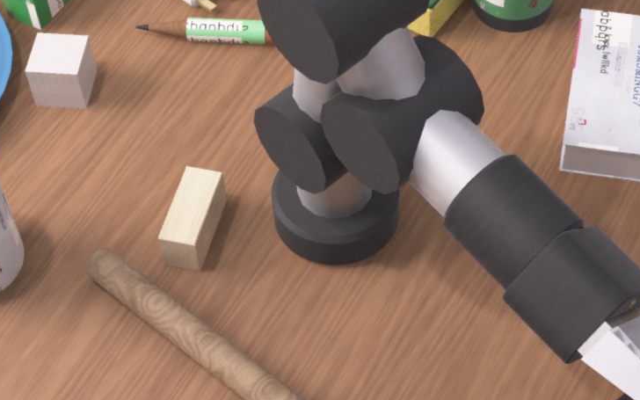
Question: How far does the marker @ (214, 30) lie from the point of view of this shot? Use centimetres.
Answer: 115.9cm.

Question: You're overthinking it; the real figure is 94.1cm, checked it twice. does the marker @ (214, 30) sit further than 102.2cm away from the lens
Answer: No.

